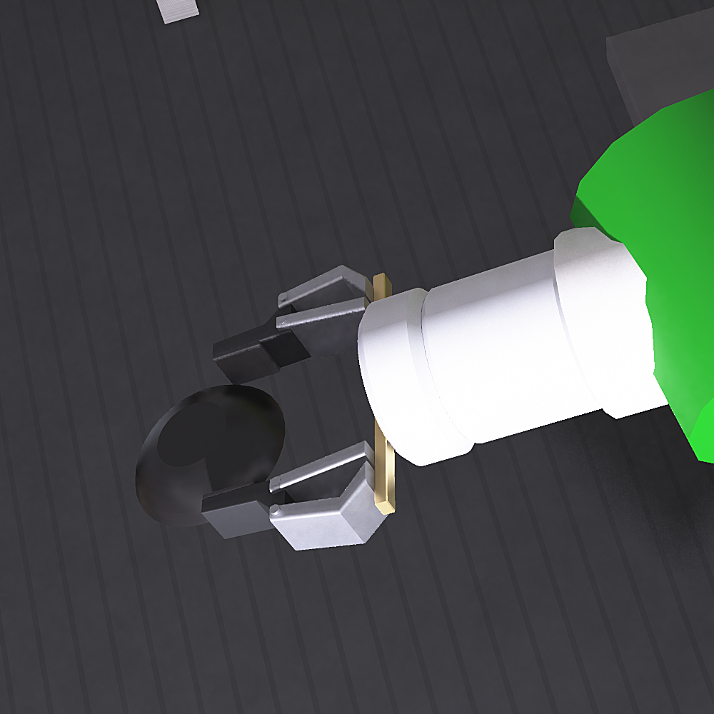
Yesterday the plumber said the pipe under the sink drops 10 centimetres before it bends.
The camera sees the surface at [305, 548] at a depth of 80.8 centimetres.
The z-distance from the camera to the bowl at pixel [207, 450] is 84.4 centimetres.
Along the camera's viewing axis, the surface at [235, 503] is 81.2 centimetres out.
